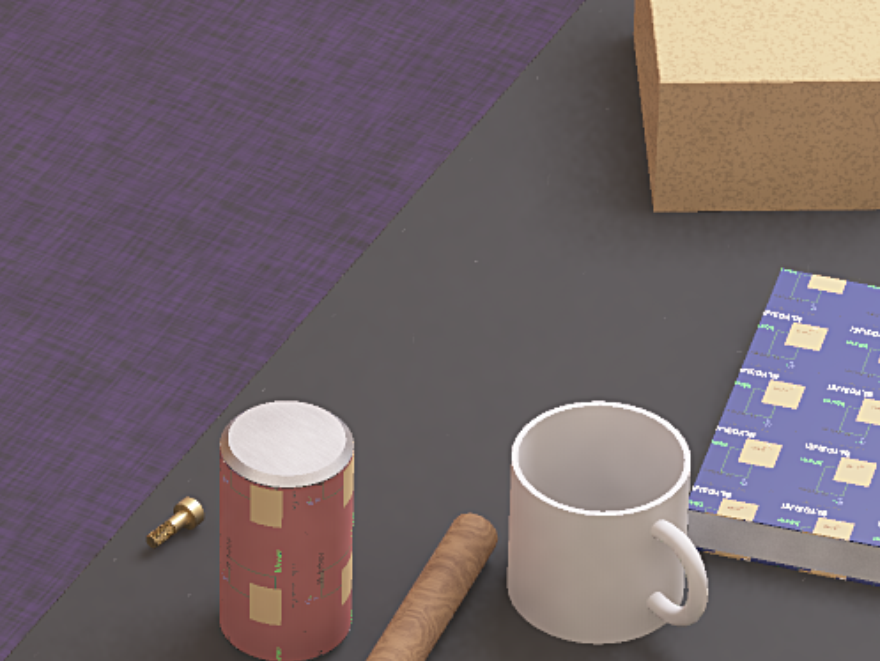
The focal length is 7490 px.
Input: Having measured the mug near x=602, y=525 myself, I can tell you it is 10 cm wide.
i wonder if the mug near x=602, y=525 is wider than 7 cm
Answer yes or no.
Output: yes
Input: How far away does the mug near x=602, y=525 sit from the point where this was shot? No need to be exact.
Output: 424 cm
